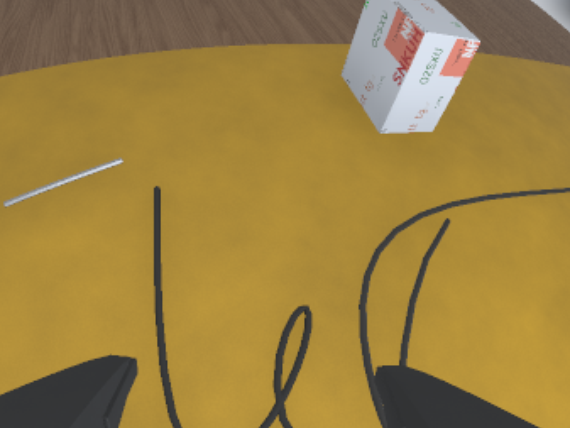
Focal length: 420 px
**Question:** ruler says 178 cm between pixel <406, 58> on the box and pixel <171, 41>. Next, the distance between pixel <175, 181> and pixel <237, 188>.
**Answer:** 3 cm.

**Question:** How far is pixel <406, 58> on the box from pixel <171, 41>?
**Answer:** 178 cm.

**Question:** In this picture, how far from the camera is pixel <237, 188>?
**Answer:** 21 cm.

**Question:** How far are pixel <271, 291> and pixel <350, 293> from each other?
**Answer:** 4 cm.

